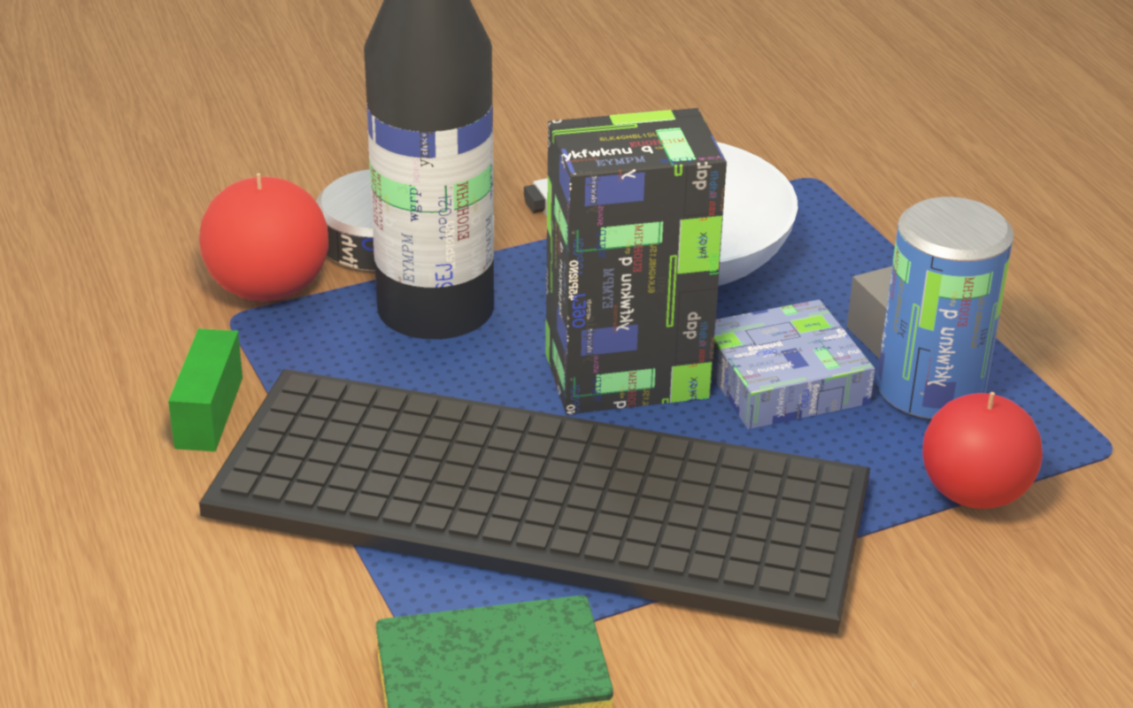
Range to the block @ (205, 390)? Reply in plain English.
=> 1127 millimetres or so.
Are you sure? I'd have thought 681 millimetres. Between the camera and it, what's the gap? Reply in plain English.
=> It's roughly 1127 millimetres from the lens.
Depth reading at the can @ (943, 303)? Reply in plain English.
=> It's about 1116 millimetres away.
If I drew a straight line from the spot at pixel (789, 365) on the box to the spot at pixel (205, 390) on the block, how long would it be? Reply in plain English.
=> It's about 346 millimetres.
